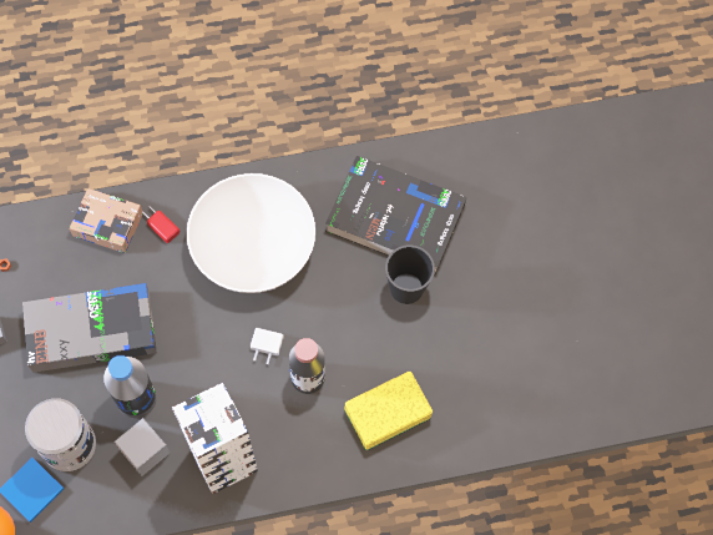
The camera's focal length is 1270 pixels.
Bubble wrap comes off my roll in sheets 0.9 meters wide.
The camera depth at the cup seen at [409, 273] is 1.8 meters.
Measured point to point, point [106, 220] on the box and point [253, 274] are 0.2 meters apart.
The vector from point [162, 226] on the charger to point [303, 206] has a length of 0.2 meters.
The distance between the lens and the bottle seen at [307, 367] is 1.7 meters.
